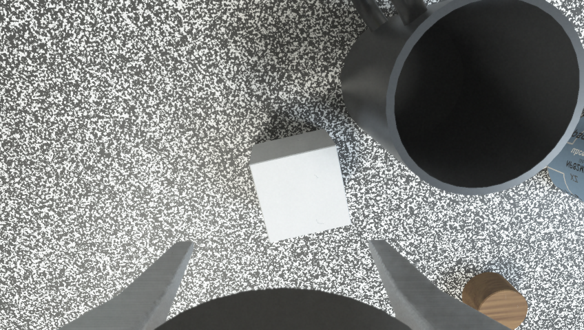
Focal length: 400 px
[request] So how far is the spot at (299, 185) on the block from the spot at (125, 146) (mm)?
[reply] 111 mm
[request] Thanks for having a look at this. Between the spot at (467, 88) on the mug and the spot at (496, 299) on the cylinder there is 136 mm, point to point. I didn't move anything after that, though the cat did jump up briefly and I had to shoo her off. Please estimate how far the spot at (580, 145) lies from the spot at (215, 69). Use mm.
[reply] 212 mm
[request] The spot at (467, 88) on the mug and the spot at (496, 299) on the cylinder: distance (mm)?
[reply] 136 mm
